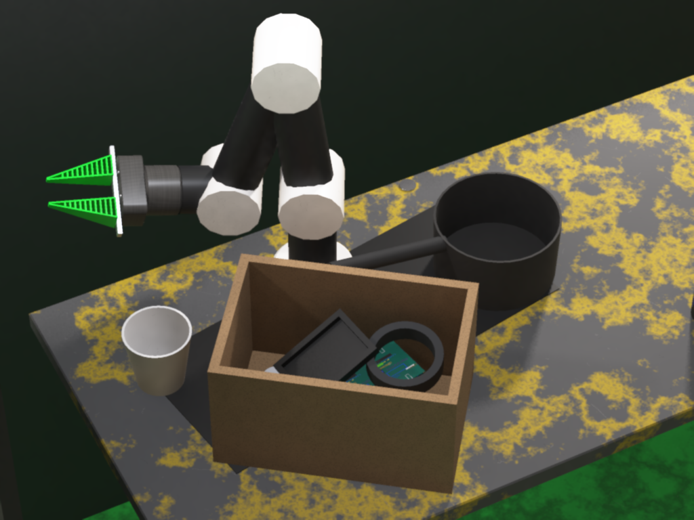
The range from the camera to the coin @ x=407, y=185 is 3.17 m.
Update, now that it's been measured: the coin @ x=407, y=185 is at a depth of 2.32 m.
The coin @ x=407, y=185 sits 2.32 m from the camera.
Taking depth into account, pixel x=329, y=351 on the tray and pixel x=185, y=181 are 0.23 m apart.
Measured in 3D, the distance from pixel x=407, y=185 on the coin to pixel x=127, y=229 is 0.35 m.
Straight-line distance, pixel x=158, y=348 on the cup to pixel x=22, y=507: 0.65 m.
